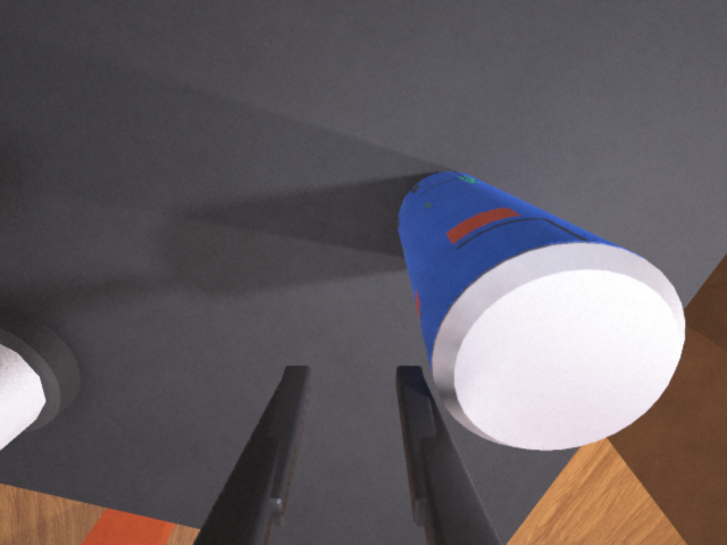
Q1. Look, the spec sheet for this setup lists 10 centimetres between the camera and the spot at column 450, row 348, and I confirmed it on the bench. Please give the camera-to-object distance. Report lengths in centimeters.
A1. 10 centimetres

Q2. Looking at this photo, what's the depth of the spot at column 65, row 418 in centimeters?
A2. 35.5 centimetres

